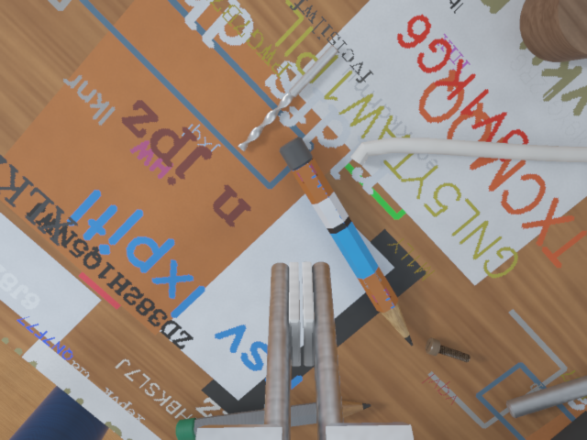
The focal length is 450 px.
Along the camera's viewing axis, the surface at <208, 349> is 0.217 m out.
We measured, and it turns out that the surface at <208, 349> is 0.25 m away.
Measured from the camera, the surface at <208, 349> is 0.25 m away.
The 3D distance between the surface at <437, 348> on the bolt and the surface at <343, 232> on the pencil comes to 0.082 m.
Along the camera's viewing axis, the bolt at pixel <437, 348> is 0.236 m out.
